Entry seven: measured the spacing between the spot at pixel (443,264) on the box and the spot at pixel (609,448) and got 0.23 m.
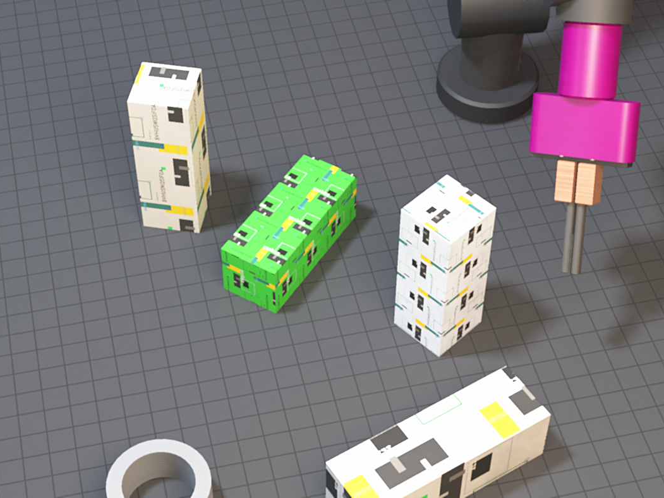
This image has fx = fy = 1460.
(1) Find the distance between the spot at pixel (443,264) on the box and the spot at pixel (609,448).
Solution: 0.23 m
